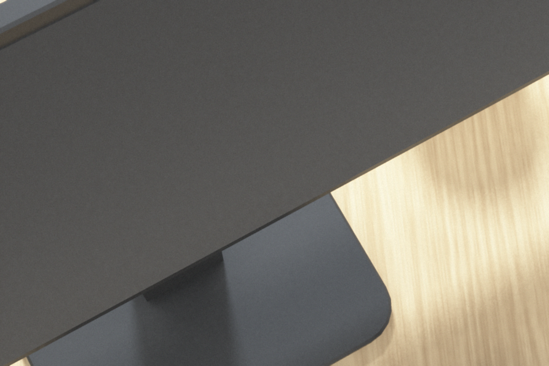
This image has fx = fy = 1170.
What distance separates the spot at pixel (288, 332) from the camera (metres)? 0.735 m
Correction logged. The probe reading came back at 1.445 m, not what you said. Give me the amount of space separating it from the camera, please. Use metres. 1.445 m
